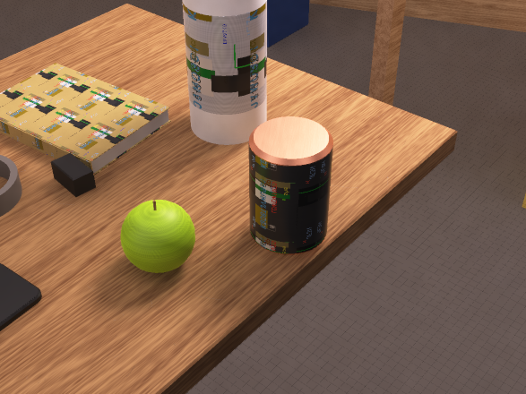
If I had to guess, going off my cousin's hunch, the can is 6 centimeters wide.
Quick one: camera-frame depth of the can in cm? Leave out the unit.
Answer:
64.7
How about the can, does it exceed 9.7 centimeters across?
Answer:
No
